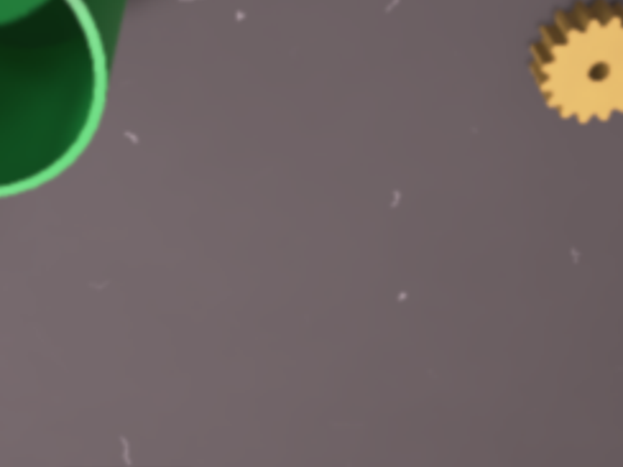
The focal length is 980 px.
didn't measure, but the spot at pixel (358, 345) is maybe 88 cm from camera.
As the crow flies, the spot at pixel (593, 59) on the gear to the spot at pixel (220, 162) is 15.6 cm.
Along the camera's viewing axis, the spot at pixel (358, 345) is 49.4 cm out.
